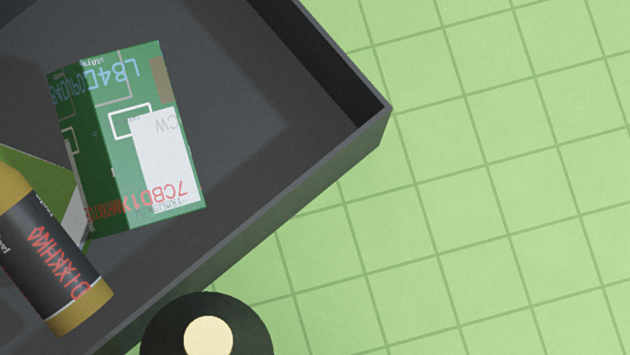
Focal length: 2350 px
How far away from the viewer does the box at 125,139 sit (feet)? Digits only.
5.4
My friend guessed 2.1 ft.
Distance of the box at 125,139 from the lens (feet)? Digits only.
5.4
